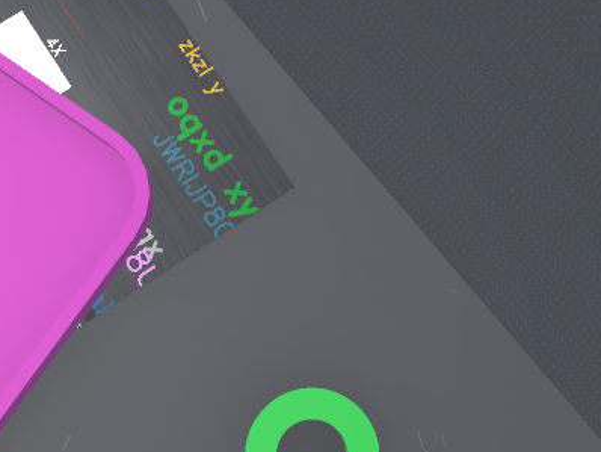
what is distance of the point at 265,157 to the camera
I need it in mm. 403 mm.
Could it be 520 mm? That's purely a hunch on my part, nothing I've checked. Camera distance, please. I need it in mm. 403 mm.
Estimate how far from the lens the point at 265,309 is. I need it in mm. 391 mm.
